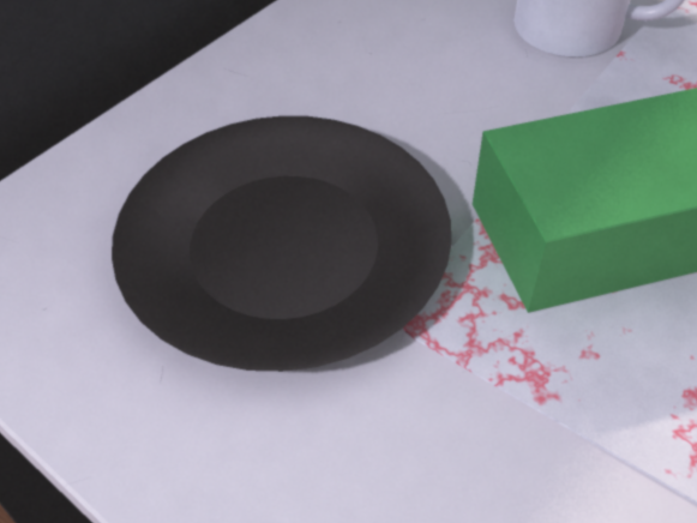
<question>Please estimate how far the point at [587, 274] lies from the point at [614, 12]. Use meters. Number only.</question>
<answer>0.233</answer>
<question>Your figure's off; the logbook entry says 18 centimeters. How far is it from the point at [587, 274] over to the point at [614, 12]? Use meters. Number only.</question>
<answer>0.18</answer>
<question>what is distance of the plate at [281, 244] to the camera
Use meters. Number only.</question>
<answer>0.377</answer>
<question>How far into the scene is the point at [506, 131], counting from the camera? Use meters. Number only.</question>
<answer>0.358</answer>
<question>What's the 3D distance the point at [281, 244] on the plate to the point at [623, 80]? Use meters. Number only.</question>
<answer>0.213</answer>
